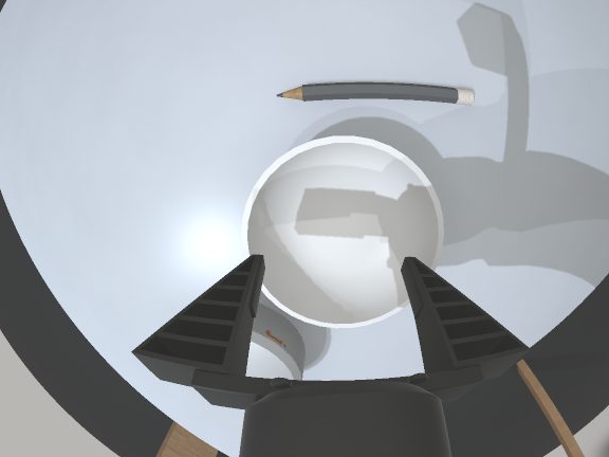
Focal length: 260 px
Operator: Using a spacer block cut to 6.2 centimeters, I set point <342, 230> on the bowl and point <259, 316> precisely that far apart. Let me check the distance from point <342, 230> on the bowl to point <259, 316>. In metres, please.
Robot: 0.062 m
